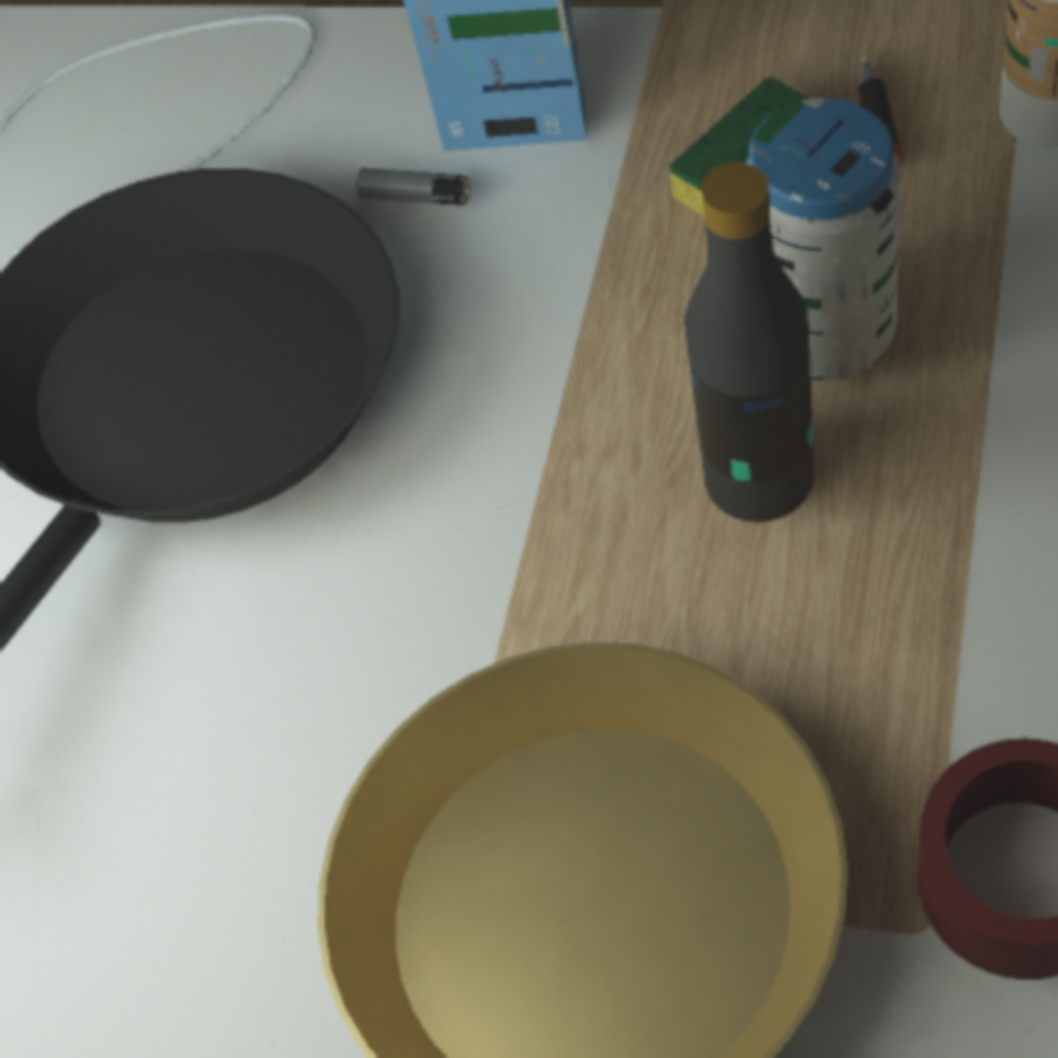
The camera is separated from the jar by 0.956 metres.
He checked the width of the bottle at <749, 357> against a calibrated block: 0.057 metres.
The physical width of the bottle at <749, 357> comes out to 0.057 metres.
